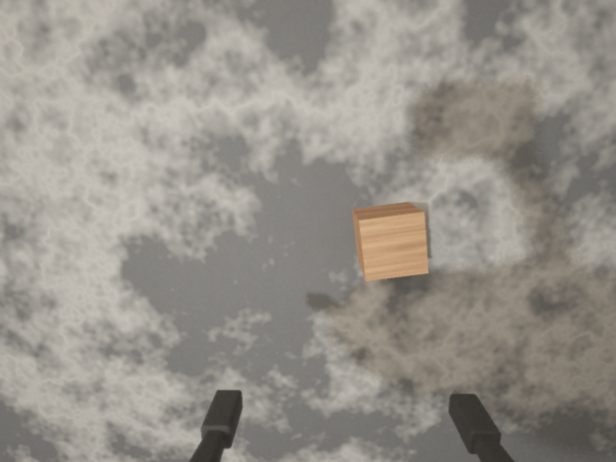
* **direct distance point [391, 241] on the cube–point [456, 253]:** 6.7cm
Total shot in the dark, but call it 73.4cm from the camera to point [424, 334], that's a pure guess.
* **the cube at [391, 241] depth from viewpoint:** 19.5cm
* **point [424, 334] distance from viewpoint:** 24.9cm
